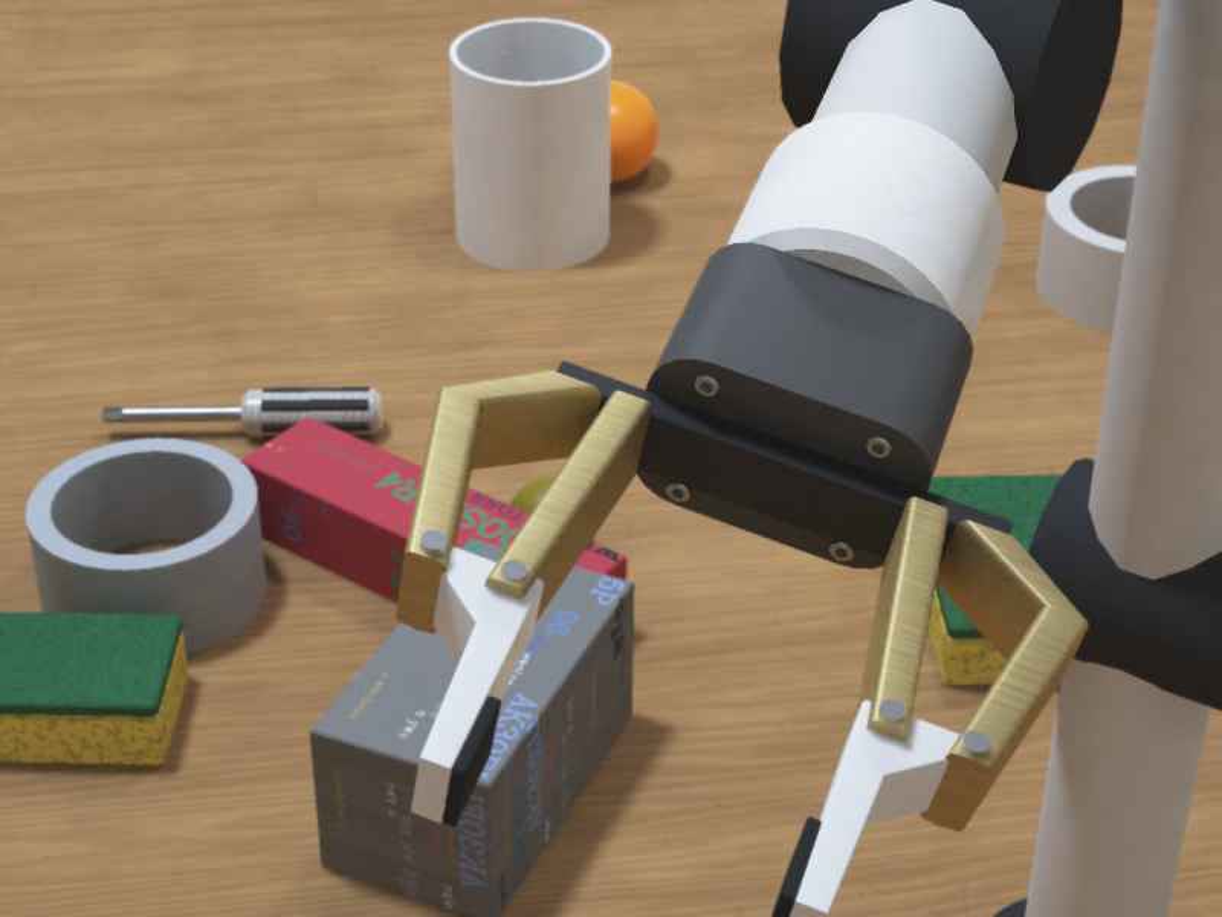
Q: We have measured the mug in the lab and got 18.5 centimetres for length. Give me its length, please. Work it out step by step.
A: Physical size ≈ 18.5 cm (given)
Answer: 18.5 cm
